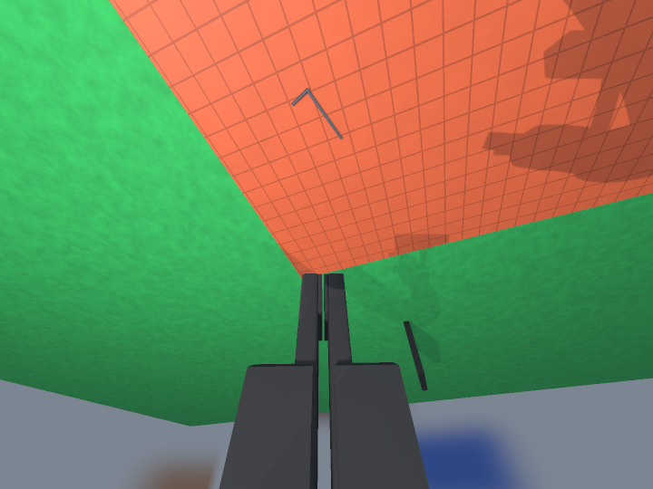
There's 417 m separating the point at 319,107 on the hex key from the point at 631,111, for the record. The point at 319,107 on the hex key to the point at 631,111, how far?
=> That 417 m doesn't fit this picture. I'd estimate 417 mm.
